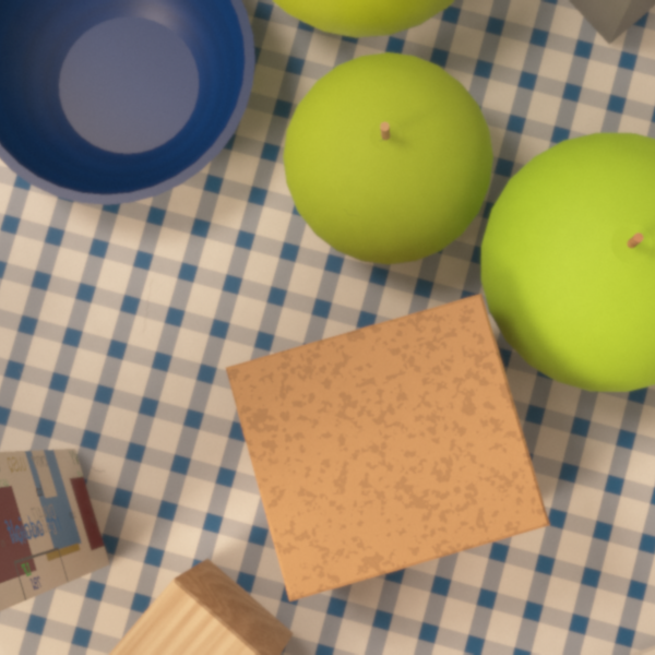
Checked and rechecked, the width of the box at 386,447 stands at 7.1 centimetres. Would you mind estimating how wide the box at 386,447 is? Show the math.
Real span = 7.1 cm (as stated)
No estimate is needed, so the answer is 7.1 cm.
